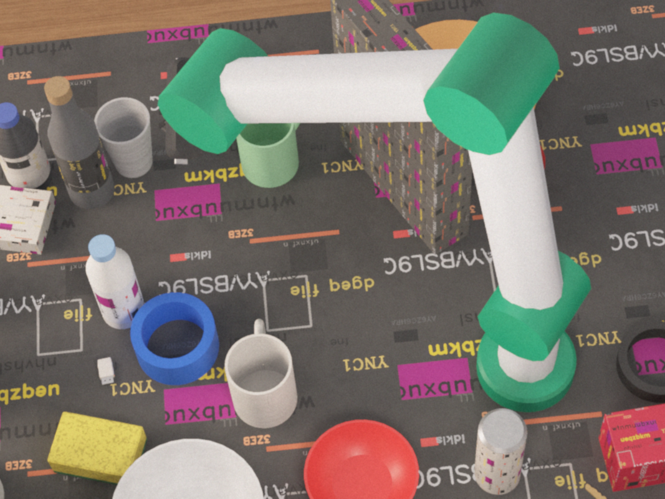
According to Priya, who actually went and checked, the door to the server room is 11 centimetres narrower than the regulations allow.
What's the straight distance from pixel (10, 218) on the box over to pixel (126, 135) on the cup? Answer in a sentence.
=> As the crow flies, pixel (10, 218) on the box to pixel (126, 135) on the cup is 19 centimetres.
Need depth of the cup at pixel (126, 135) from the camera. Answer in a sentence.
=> The cup at pixel (126, 135) has a depth from the camera of 207 centimetres.
